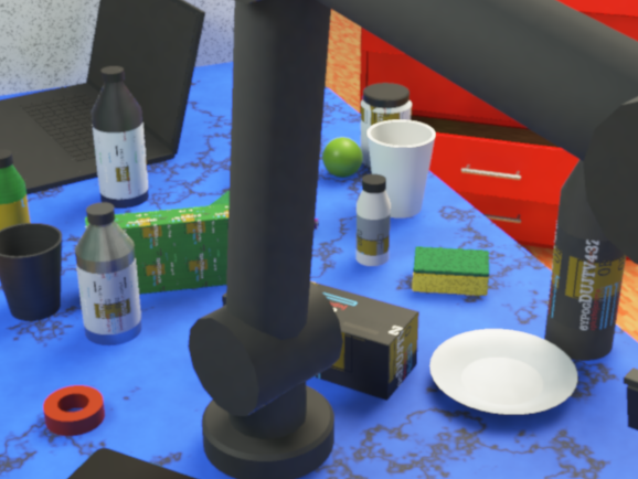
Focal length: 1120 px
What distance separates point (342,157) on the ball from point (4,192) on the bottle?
48.2 cm
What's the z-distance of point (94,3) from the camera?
193.2 cm
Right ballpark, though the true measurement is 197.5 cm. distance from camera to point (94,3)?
197.5 cm
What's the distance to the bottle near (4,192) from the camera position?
140.9 cm
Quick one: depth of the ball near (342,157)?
164 cm
